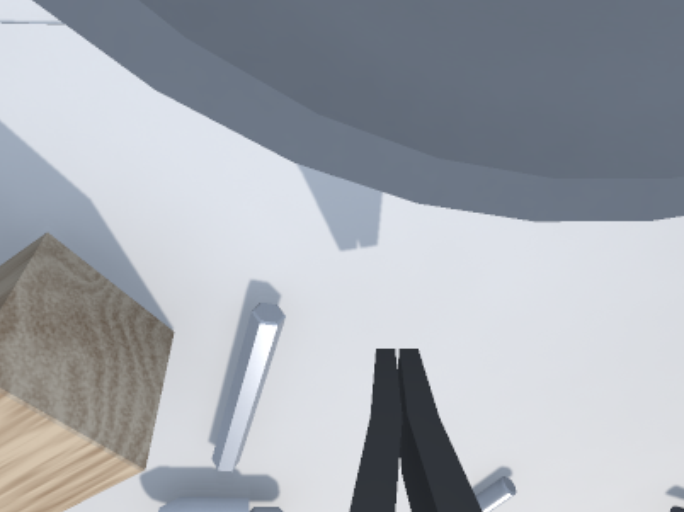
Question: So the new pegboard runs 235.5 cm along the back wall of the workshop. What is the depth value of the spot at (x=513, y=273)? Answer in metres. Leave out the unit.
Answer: 0.15

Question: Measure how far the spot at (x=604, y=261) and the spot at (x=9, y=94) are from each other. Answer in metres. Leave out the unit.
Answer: 0.153

